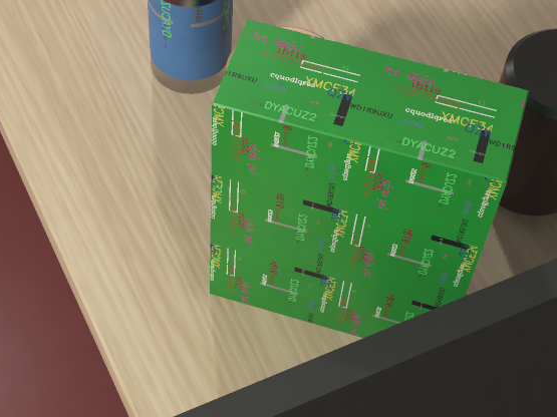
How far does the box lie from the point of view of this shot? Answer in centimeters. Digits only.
64.3
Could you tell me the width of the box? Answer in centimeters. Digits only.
15
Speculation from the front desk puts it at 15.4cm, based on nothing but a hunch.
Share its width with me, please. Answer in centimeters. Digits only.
15
